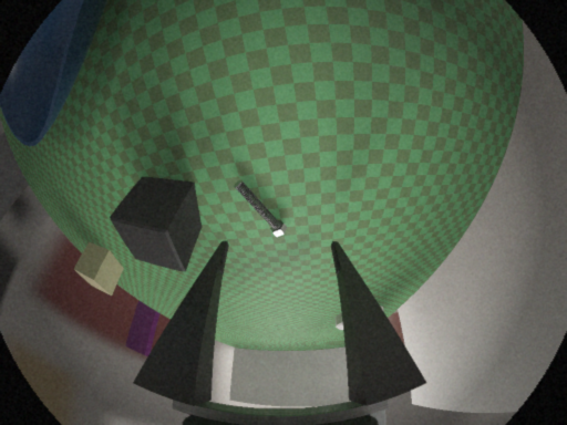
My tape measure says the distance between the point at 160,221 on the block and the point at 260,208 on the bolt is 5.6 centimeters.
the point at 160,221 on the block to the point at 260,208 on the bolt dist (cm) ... 5.6
